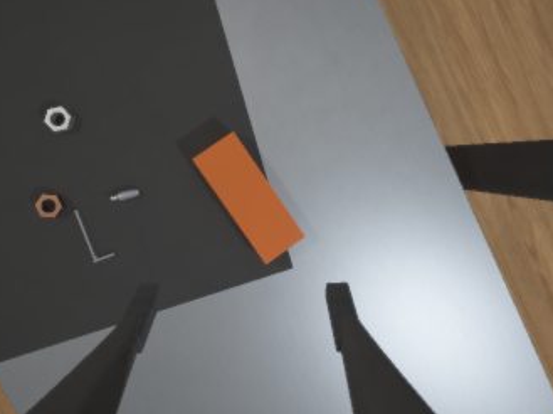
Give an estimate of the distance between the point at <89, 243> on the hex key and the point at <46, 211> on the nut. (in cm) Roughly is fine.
6 cm

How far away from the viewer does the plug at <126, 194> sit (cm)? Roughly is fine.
45 cm

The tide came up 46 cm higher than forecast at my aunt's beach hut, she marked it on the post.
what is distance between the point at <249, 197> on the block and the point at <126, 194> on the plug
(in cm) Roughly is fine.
15 cm

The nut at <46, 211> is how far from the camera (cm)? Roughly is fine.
44 cm

